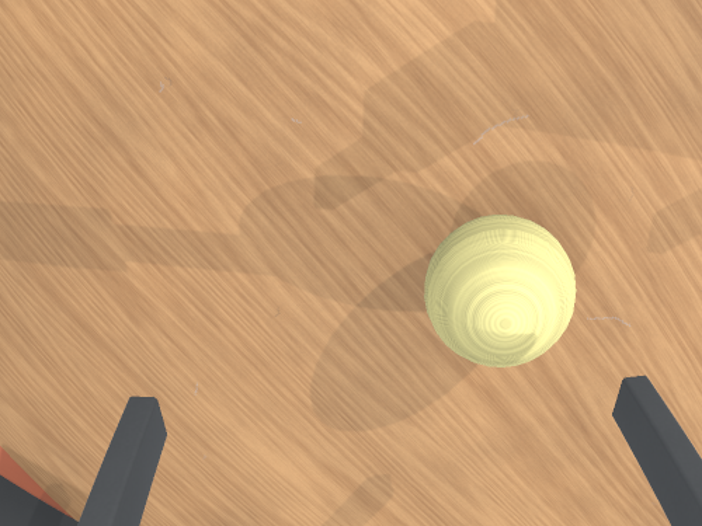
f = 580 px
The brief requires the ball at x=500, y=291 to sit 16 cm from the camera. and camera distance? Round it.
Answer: around 13 cm
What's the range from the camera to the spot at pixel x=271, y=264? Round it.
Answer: around 18 cm
